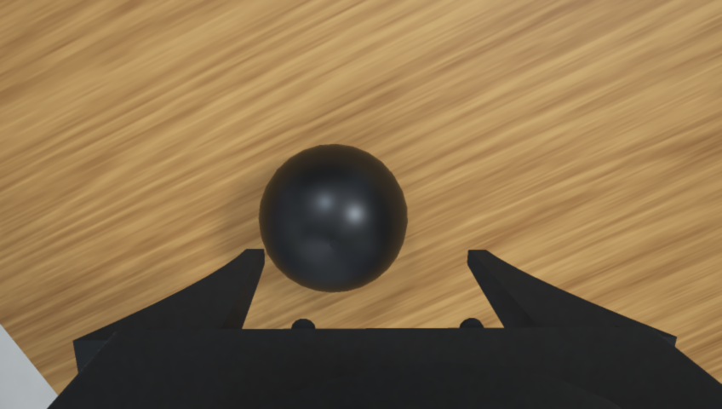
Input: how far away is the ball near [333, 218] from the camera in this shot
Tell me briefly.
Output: Its depth is about 17.1 cm.
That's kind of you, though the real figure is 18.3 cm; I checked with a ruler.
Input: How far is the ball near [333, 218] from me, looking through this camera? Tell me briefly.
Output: The depth is 18.3 cm.
